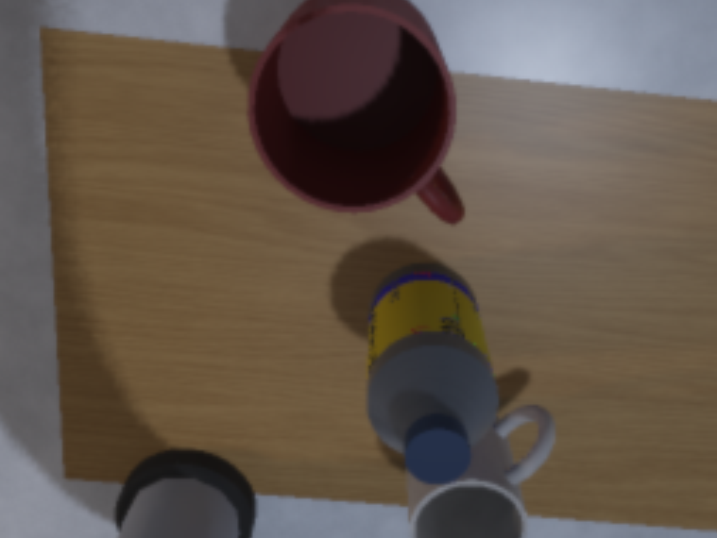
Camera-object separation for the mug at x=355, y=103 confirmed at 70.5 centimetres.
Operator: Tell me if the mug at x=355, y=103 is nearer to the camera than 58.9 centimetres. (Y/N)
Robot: N.
